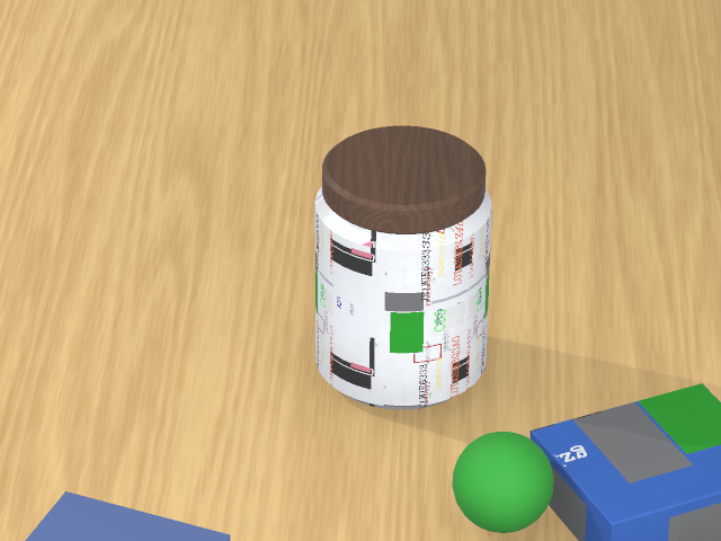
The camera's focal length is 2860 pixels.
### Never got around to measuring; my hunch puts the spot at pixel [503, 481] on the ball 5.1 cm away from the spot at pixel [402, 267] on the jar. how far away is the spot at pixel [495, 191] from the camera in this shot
The depth of the spot at pixel [495, 191] is 144.8 cm.

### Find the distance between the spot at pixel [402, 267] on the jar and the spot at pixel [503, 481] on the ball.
The straight-line distance between the spot at pixel [402, 267] on the jar and the spot at pixel [503, 481] on the ball is 11.1 cm.

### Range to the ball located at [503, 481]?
Seen from the camera, the ball located at [503, 481] lies at a depth of 118.7 cm.

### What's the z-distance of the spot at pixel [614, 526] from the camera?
The camera sees the spot at pixel [614, 526] at a depth of 117.5 cm.

